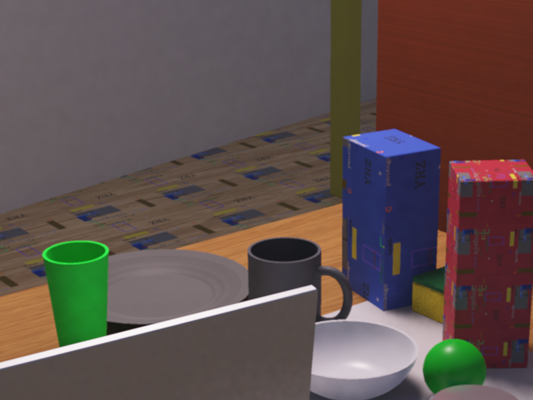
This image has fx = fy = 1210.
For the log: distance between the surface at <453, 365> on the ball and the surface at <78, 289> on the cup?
14 inches.
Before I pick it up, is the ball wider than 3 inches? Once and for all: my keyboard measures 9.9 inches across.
No.
